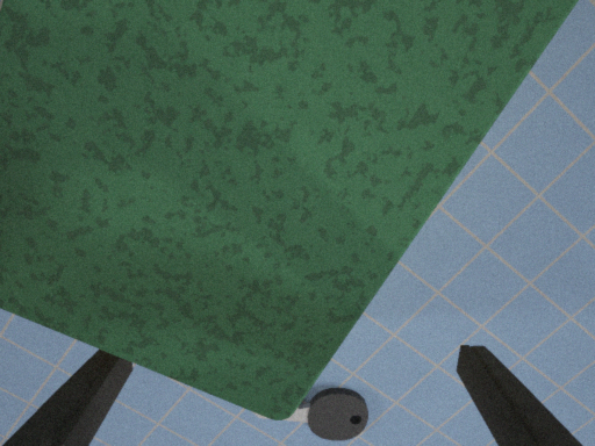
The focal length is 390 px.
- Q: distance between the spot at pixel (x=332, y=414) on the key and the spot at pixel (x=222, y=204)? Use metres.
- 0.093 metres
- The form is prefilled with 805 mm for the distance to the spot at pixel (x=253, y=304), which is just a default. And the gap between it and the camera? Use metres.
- 0.073 metres
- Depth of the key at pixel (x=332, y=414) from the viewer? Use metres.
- 0.127 metres
